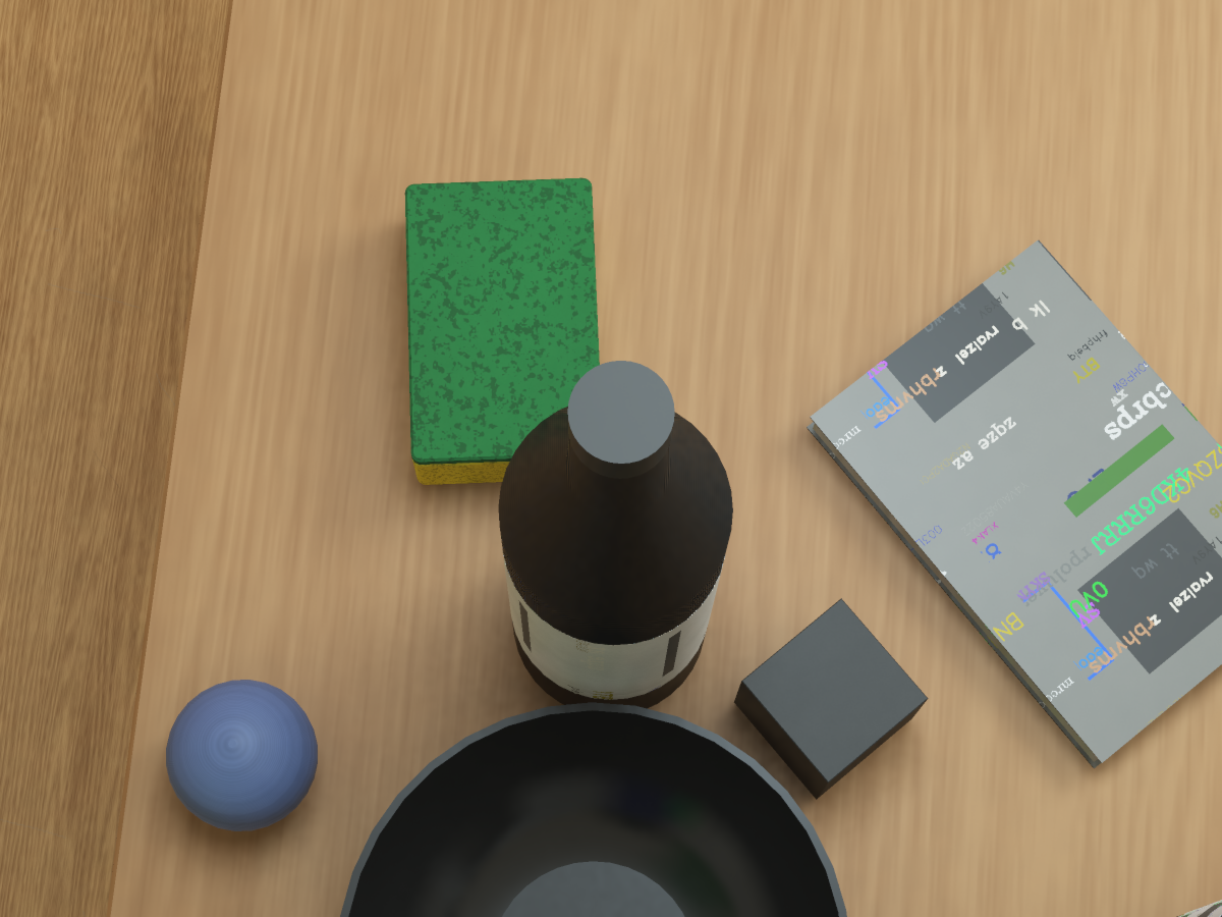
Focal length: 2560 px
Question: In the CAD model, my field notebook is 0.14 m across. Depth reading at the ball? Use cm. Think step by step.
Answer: Physical size: about 5.5 cm
Endpoints: (166, 755), (317, 755)
Apparent size = 317 - 166 = 151 px
Depth = focal length * physical size / apparent size = 2560 * 5.5 / 151 = 93.2 cm
